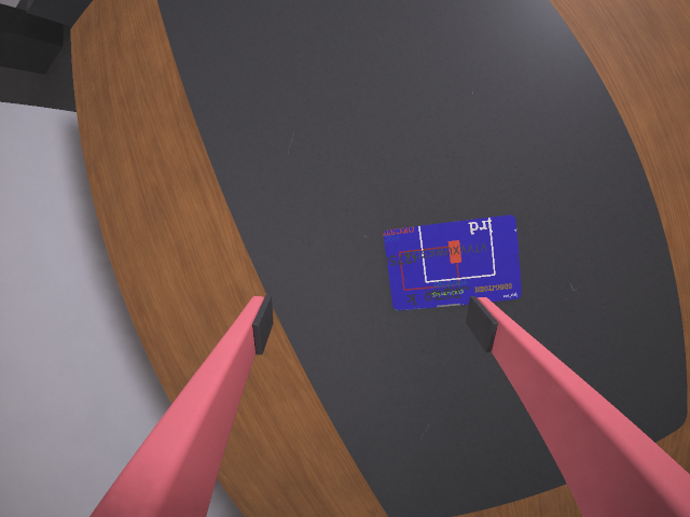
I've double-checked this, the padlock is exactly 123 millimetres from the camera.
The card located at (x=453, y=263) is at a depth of 210 millimetres.
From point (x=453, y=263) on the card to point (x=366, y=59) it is 149 millimetres.
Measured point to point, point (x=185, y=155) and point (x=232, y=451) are 288 millimetres apart.
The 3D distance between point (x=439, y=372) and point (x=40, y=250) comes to 559 millimetres.
